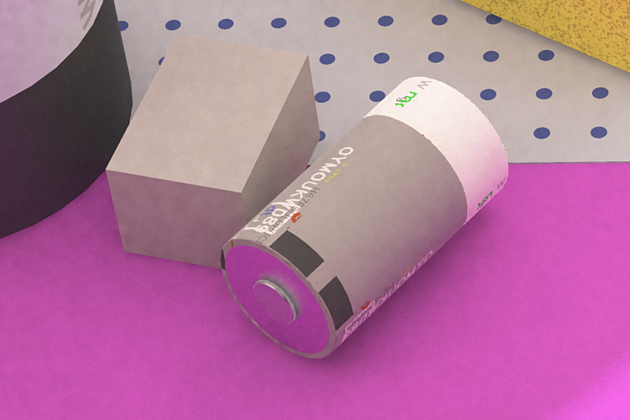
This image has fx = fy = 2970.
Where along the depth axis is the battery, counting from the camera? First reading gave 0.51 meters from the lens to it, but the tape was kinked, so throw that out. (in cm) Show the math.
Physical size: about 3.2 cm
Edge pixels: (315, 161), (416, 270)
Size in the image = sqrt((416 - 315)^2 + (270 - 161)^2) = 149 px
Distance = focal length * physical size / size in the image = 2970 * 3.2 / 149 = 63.8 cm
